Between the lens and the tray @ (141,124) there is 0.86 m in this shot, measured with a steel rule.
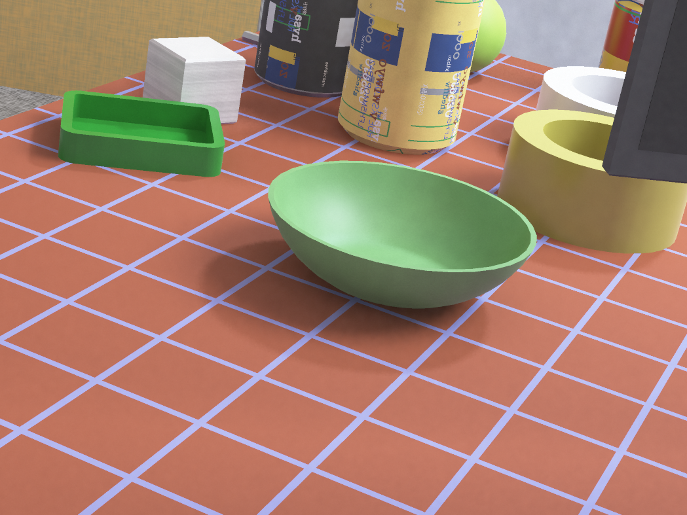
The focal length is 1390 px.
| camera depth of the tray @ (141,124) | 0.86 m |
